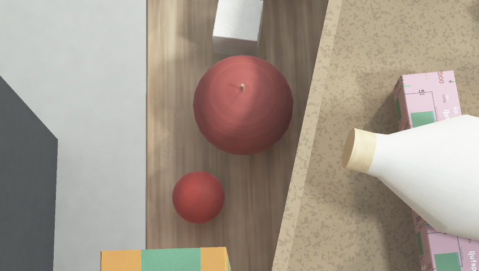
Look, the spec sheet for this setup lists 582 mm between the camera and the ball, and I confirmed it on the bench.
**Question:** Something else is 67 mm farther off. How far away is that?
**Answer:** 649 mm

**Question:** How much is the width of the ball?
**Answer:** 42 mm

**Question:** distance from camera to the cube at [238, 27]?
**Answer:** 627 mm

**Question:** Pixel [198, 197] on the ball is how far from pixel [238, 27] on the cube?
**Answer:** 151 mm

